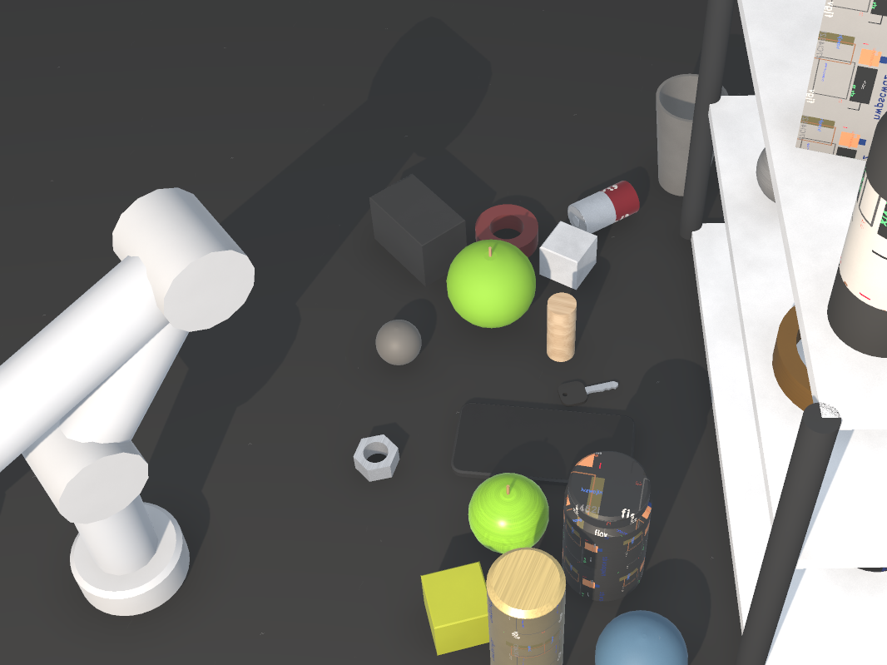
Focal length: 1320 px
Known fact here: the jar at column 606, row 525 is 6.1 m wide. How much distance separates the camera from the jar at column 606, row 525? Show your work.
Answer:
6.1 m can't be right, so I'll go by the picture.
True size ≈ 6.1 cm
Endpoints: (563, 524), (648, 528)
Size in the image = sqrt((648 - 563)^2 + (528 - 524)^2) = 85 px
Distance = focal length * true size / size in the image = 1320 * 6.1 / 85 = 94.7 cm
